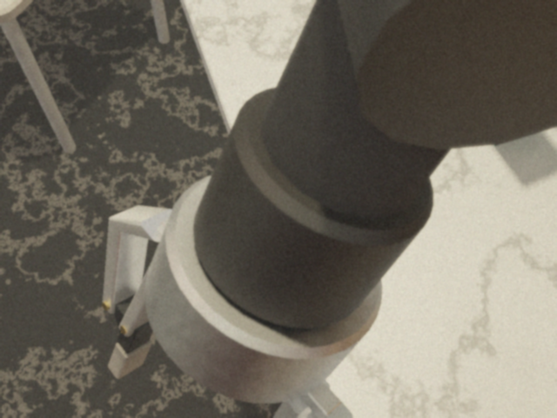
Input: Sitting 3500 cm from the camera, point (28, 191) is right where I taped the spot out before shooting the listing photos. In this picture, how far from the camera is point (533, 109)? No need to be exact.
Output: 15 cm.
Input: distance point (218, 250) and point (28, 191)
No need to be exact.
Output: 139 cm.
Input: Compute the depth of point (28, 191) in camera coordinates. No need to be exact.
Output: It looks closer to 147 cm, so I'd double-check that 3500 cm.
